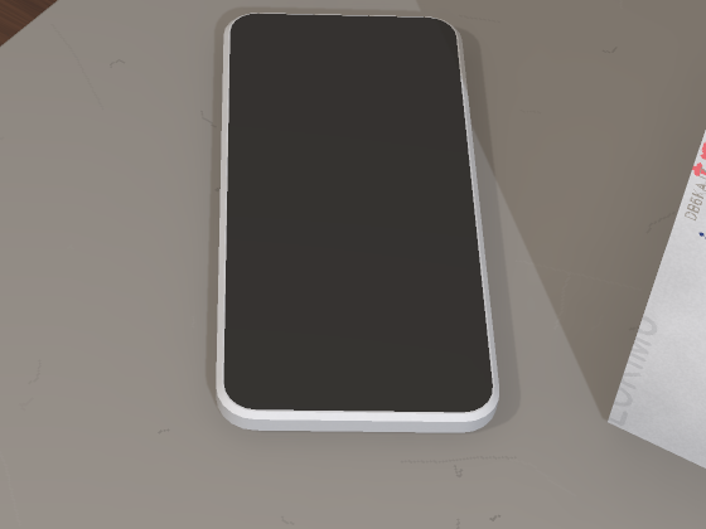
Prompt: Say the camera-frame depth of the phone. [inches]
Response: About 18.3 in

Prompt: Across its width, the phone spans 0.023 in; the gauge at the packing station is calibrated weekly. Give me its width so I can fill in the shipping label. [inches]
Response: That 0.023 in doesn't fit this picture. I'd estimate 2.9 in.

